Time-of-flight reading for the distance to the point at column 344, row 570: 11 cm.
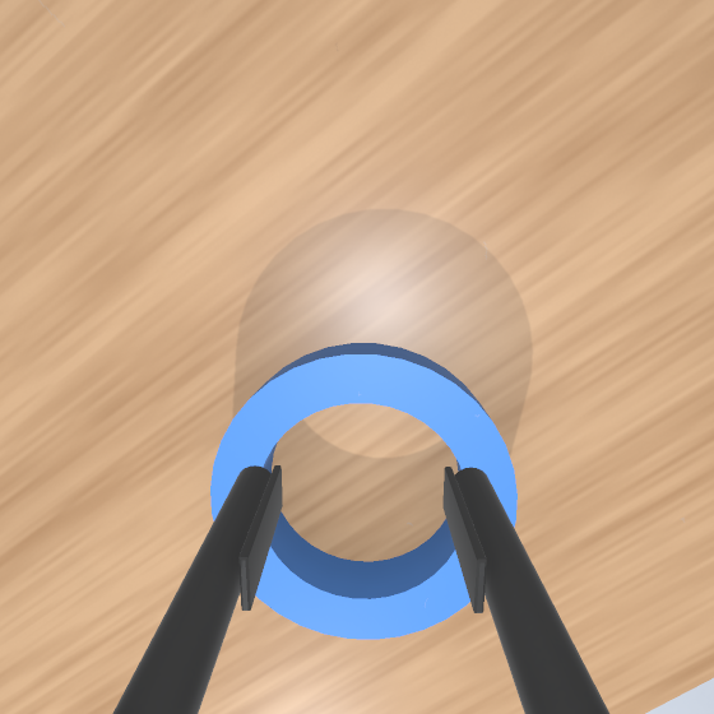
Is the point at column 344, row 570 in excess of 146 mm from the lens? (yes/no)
no

